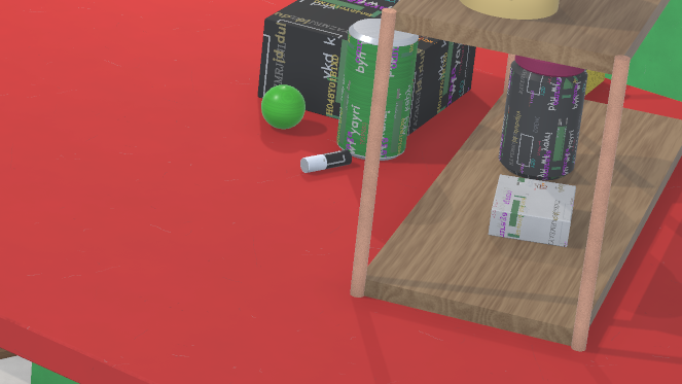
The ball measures 0.04 metres across.
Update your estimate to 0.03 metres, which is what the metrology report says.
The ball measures 0.03 metres across.
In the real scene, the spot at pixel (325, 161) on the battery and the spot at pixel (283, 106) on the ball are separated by 0.07 metres, point to point.
